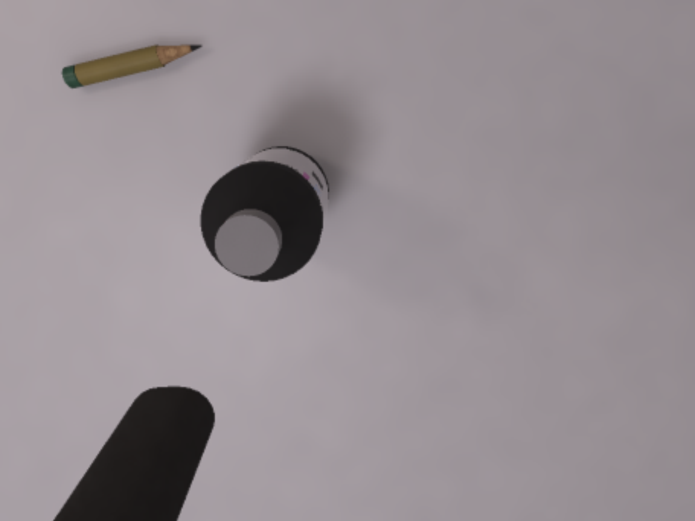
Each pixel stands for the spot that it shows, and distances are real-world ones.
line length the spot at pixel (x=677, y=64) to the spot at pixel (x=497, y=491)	359 mm
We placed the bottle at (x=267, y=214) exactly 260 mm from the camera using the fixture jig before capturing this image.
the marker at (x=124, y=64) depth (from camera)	337 mm
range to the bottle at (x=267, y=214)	260 mm
